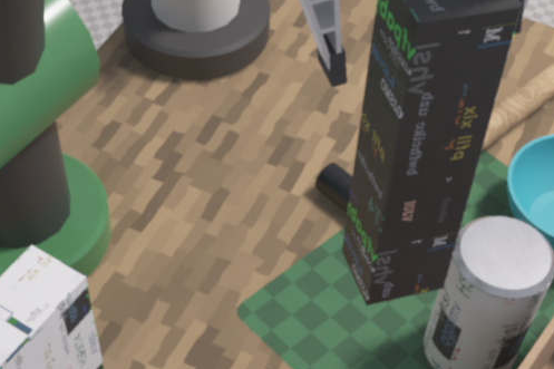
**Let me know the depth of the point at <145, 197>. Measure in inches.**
31.4 inches.

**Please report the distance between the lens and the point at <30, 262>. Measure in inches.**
21.3 inches.

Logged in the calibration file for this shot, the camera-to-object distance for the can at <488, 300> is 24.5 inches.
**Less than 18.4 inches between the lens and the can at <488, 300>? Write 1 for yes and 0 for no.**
0

